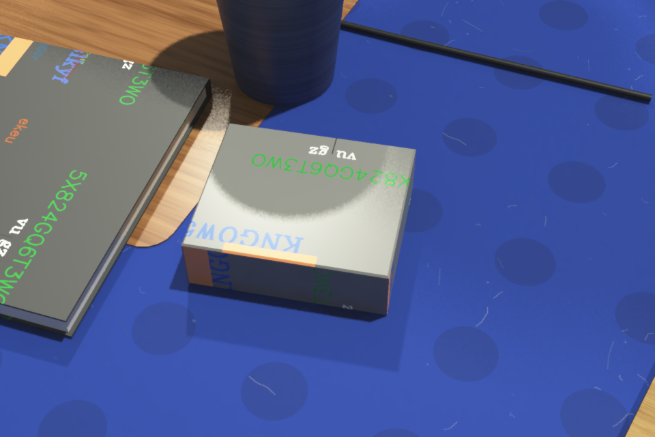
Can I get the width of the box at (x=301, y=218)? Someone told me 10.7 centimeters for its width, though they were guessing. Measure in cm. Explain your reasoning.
Depth ≈ 41.3 cm
Edges: (199, 199), (403, 232)
Size in the image = √((403 - 199)² + (232 - 199)²) = 207 px
Focal length ≈ 990 px
Actual size = depth × size in the image / focal length = 41.3 × 207 / 990 = 8.6 cm
